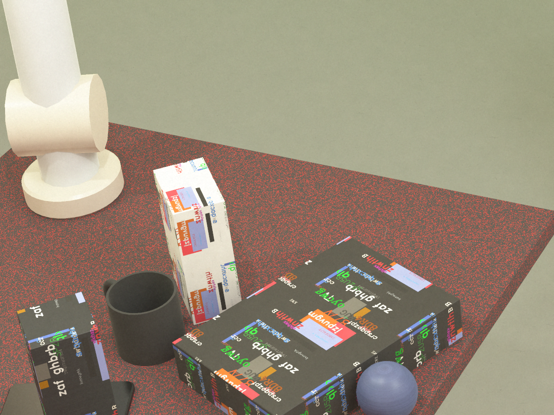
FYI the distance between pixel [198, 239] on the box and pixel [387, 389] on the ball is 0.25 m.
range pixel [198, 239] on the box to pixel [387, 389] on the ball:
0.25 m
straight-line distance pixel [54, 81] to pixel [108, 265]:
0.2 m
